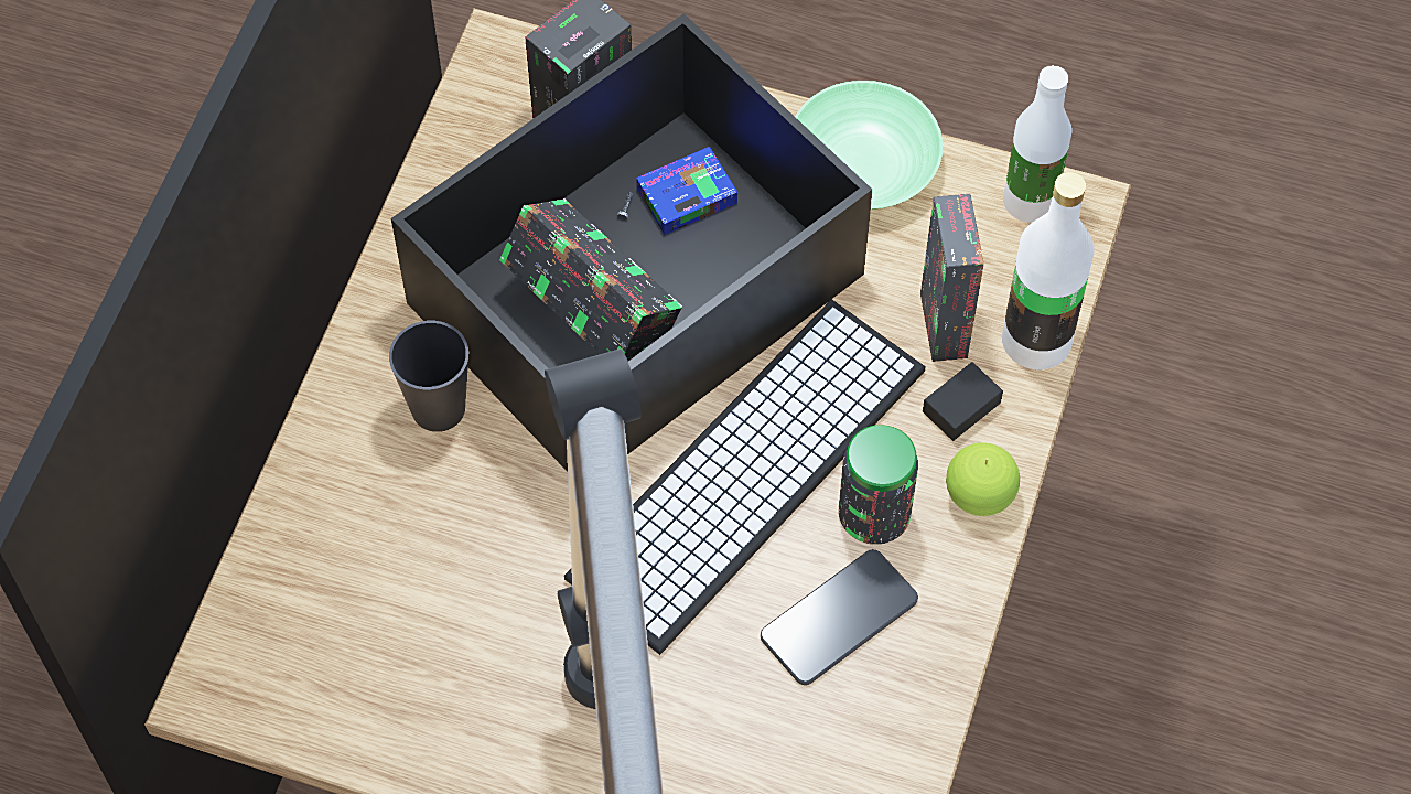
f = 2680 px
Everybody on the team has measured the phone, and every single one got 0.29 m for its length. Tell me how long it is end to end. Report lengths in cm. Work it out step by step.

True size = 29.0 cm (given)
There's nothing to calculate: the length is 29.0 cm.
